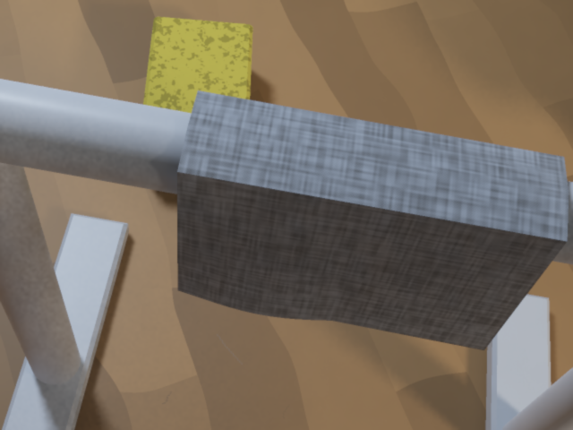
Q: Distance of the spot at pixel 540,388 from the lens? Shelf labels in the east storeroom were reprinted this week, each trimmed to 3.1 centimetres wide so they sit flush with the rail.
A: about 41 centimetres
